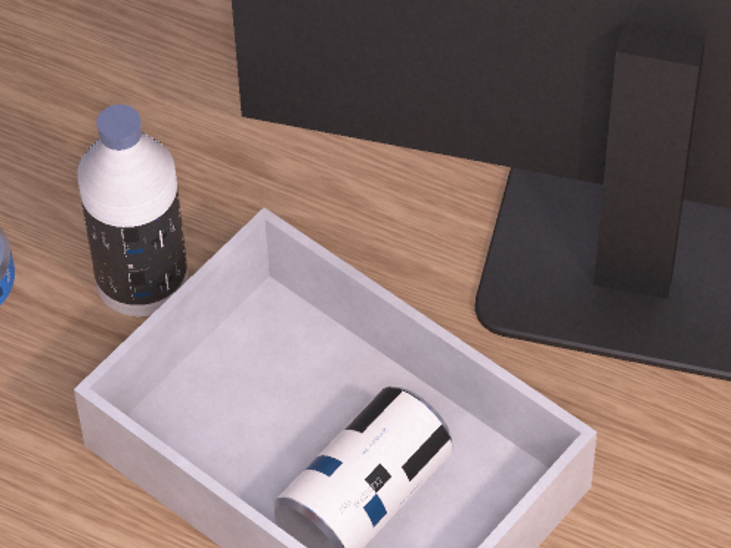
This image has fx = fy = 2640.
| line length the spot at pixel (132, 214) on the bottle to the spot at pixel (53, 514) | 0.2 metres |
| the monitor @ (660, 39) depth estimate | 1.7 metres |
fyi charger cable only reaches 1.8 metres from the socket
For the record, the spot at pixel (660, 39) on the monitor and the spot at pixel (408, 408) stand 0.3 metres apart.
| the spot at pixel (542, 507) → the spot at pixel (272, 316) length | 0.3 metres |
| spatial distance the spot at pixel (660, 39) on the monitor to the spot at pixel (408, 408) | 0.3 metres |
